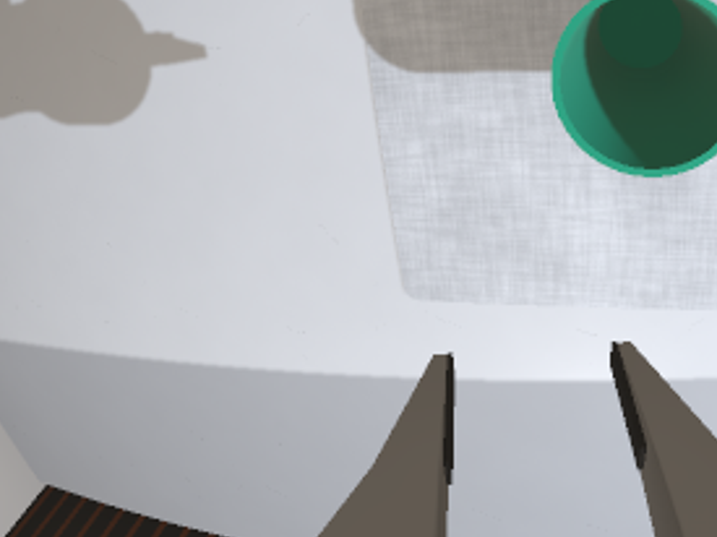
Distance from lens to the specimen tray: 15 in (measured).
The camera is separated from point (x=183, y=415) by 22.7 in.
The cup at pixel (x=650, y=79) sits 10.3 in from the camera.
